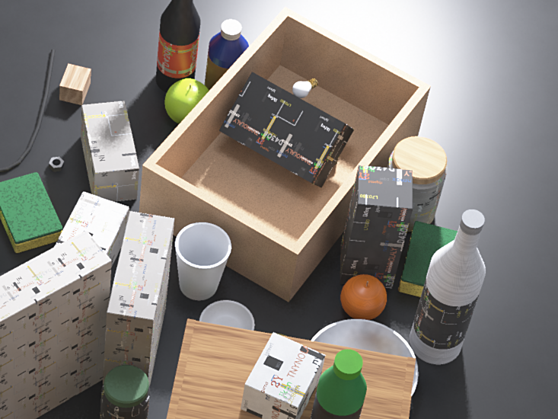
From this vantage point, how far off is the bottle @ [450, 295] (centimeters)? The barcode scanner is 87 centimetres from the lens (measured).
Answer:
257 centimetres
